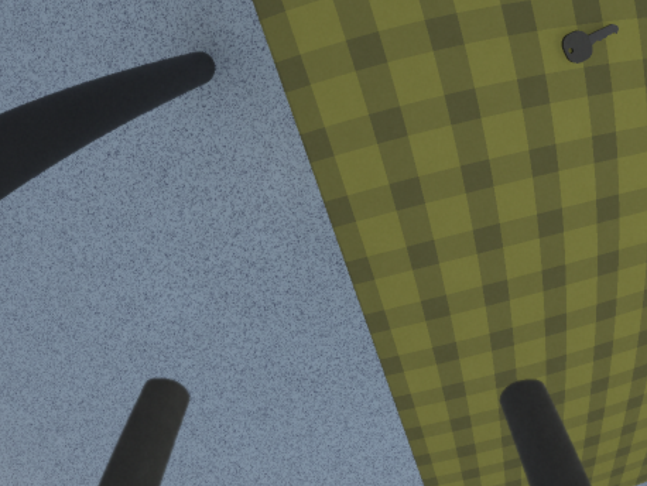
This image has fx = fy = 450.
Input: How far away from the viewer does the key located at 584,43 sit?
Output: 24.4cm
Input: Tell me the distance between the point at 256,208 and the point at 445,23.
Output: 103.7cm
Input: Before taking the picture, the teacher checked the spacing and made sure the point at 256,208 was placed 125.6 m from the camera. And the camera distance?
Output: That 125.6 m doesn't fit this picture. I'd estimate 125.6cm.
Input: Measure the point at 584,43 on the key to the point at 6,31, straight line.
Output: 145cm
